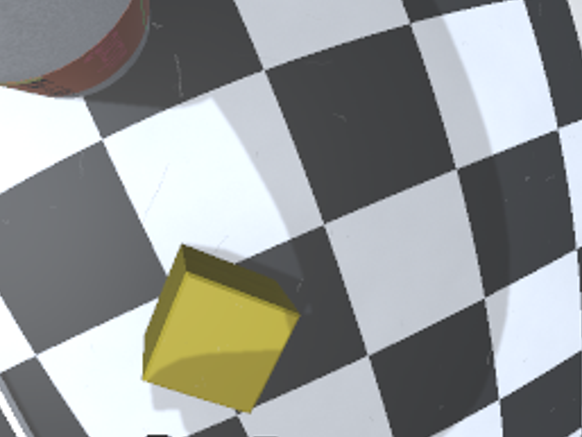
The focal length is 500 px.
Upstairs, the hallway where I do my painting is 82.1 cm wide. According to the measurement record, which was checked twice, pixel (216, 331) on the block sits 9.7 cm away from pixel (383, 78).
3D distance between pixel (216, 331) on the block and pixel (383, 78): 9.7 cm
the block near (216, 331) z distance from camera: 12.6 cm
